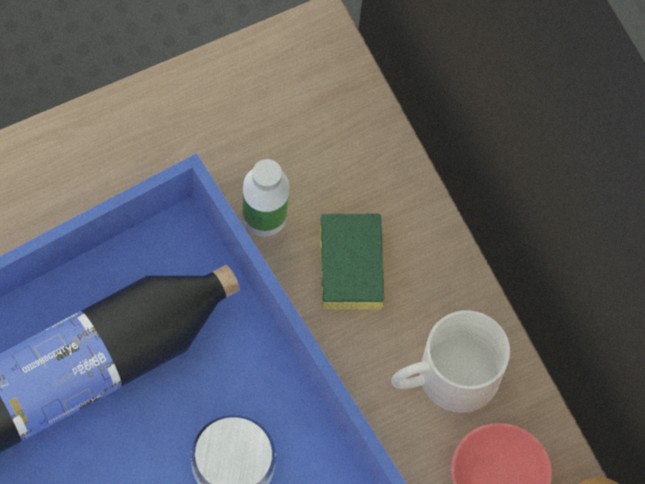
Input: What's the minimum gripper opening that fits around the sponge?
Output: 0.2ft or so.
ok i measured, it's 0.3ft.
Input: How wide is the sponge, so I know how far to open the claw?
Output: 0.3ft wide.
